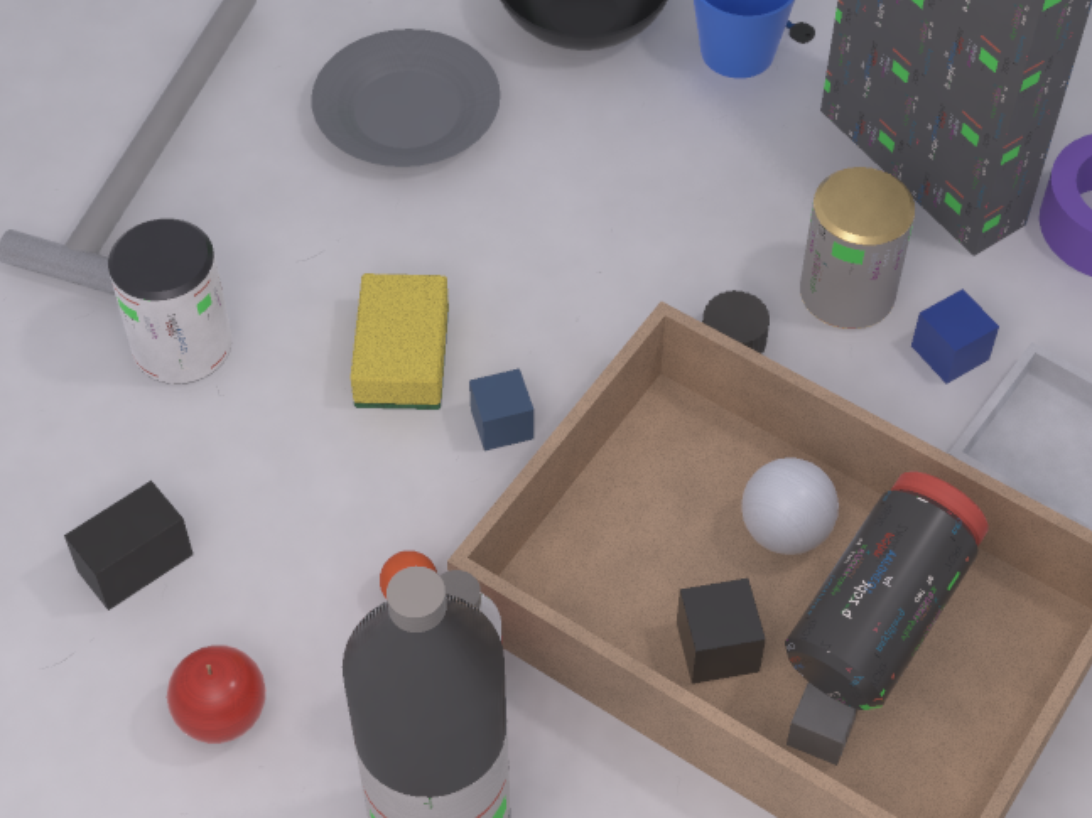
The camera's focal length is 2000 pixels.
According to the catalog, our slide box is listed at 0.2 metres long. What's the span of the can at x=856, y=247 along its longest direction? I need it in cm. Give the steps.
Distance from the camera ≈ 148.9 cm
Endpoints: (843, 328), (870, 169)
Span in pixels = sqrt((870 - 843)^2 + (328 - 169)^2) = 161 px
True span = distance from the camera * span in pixels / focal length = 148.9 * 161 / 2000 = 12.0 cm
